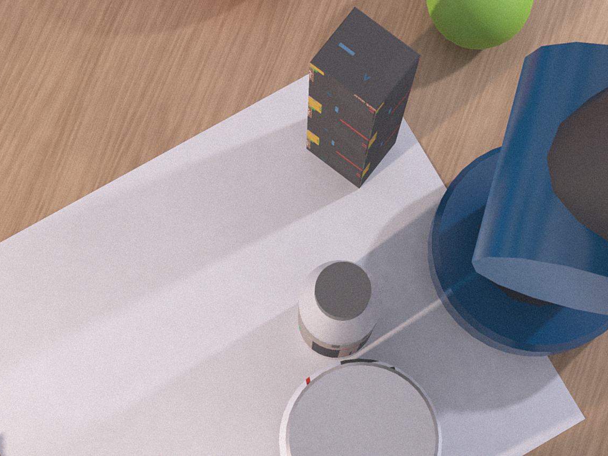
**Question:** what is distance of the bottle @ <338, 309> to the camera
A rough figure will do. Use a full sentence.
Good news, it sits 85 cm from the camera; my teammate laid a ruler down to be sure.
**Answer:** The camera is separated from the bottle @ <338, 309> by 85 cm.

